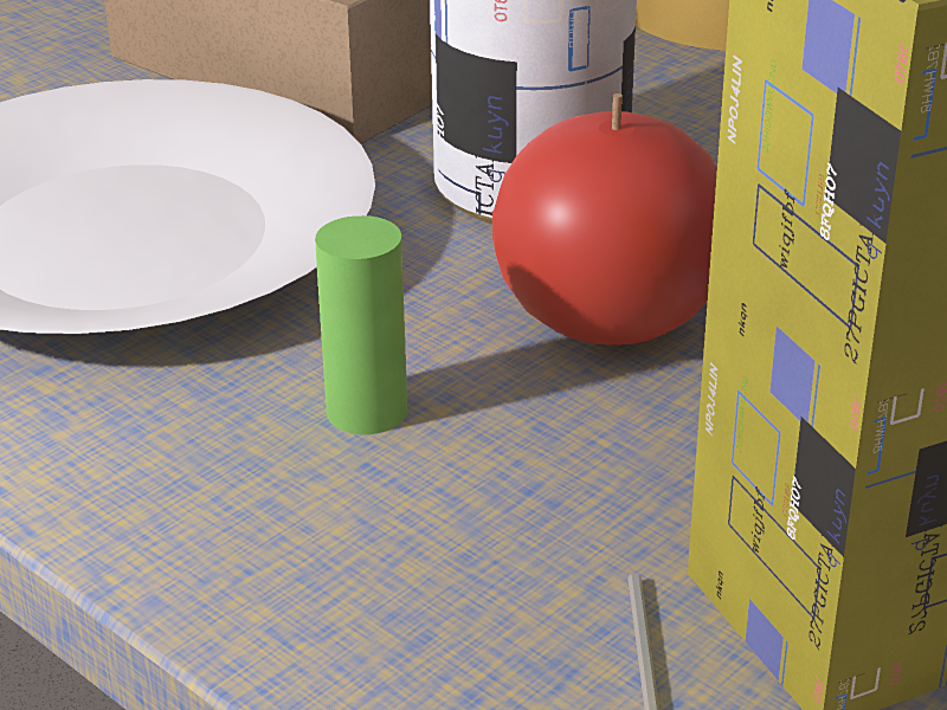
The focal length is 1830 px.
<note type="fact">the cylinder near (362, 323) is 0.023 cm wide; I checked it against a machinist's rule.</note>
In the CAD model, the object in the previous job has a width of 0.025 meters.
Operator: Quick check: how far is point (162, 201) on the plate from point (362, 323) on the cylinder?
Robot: 0.15 meters.
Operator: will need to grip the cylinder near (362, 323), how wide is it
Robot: I think there's been a mix-up: it looks like 0.023 meters, not 0.023 cm.
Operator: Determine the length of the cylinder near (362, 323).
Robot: 0.061 meters.
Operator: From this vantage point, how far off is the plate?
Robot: 0.609 meters.
